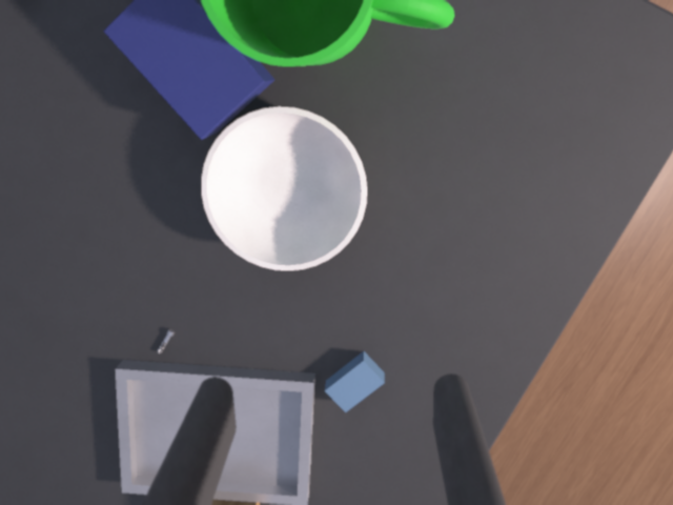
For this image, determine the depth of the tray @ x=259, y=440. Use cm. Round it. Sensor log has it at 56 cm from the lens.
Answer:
56 cm.
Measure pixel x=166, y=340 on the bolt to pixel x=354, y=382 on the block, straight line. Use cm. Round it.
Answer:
Roughly 17 cm.
